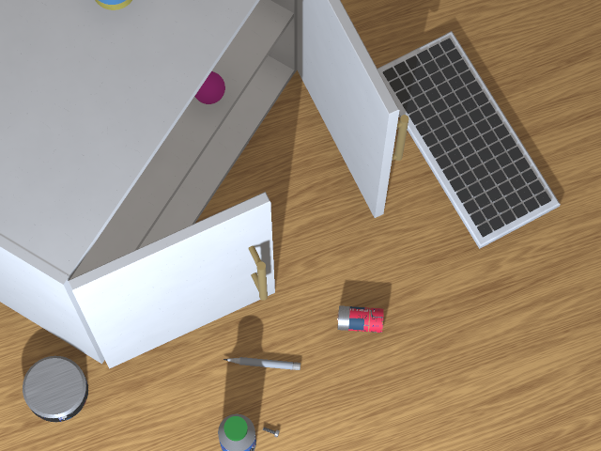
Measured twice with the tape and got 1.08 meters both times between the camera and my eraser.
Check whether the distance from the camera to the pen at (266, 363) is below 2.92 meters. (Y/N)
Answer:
Y
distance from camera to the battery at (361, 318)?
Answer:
2.24 meters
